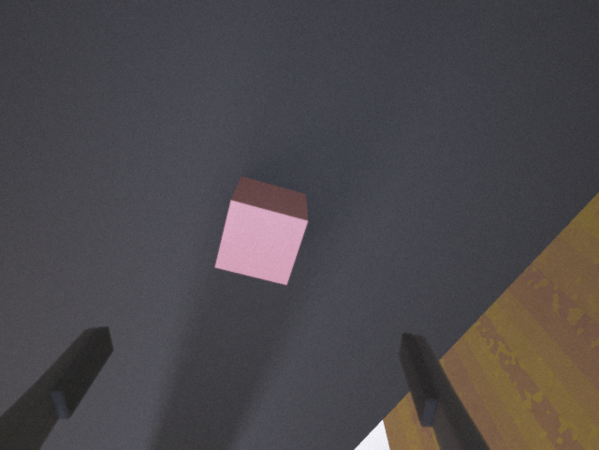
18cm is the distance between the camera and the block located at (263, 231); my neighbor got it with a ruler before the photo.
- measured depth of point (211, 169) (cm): 20.5
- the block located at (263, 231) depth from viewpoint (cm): 18
